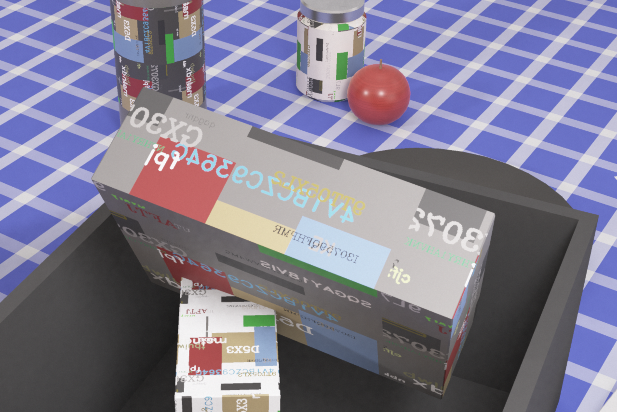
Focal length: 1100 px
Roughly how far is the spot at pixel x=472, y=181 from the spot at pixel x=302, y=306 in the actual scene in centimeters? Around 45.3 cm.
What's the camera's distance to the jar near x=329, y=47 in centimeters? Approximately 113.6 cm.
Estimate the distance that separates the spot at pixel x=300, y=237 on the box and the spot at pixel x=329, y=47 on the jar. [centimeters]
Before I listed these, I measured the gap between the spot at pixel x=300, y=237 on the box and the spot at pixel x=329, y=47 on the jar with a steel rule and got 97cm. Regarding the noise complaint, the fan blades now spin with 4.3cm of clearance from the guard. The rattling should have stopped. You said it's 97 cm.
